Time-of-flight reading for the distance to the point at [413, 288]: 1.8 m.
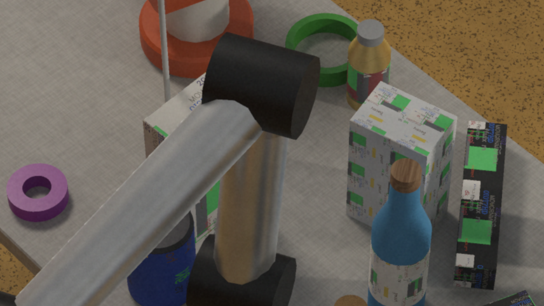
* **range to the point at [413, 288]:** 1.8 m
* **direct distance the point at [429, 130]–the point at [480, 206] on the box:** 0.12 m
